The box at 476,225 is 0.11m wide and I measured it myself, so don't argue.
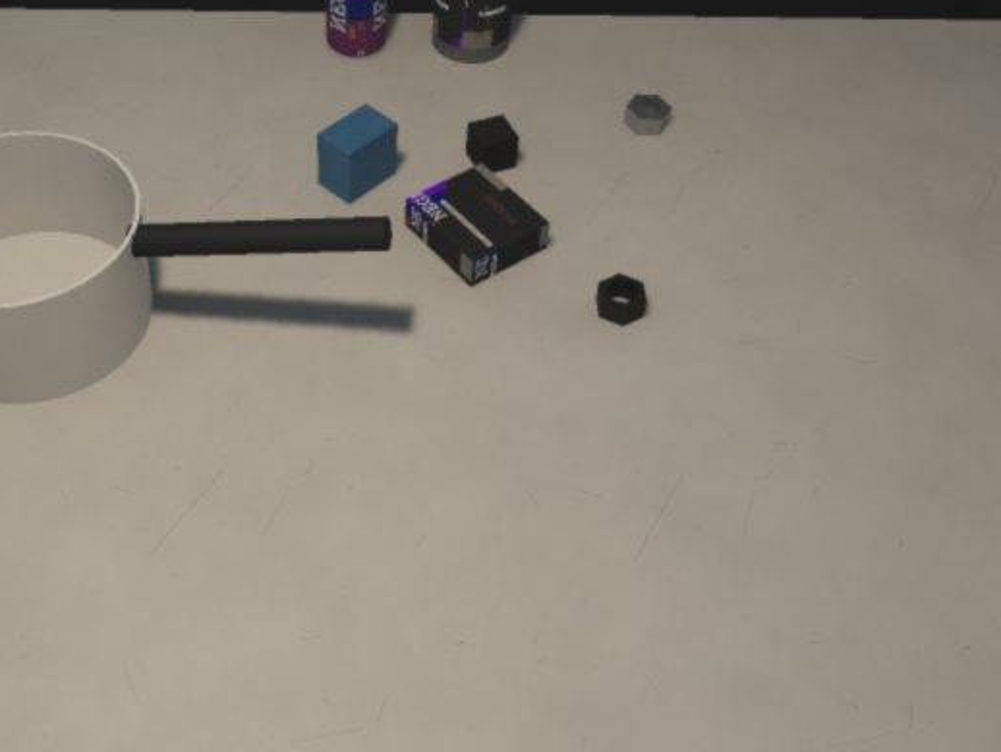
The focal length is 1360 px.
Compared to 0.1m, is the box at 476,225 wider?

Yes

